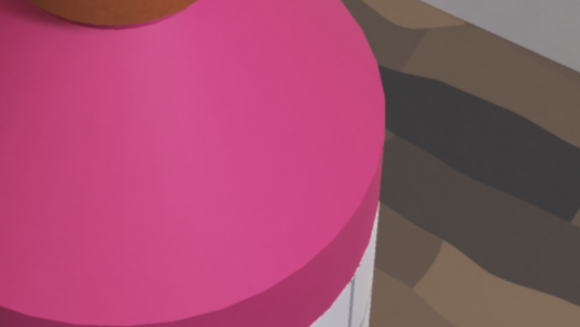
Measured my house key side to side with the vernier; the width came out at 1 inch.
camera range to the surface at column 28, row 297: 14.9 inches
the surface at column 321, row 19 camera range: 15.5 inches
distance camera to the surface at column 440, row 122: 21.1 inches
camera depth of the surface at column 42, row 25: 14.5 inches
